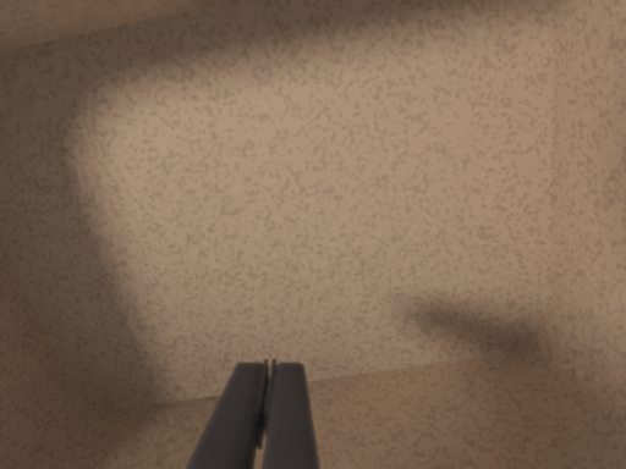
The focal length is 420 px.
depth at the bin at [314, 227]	14 cm
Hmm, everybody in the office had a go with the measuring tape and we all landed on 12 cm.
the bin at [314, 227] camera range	12 cm
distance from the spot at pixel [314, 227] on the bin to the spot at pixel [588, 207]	6.9 cm
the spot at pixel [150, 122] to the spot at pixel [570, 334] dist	12.9 cm
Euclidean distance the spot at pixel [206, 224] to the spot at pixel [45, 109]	5 cm
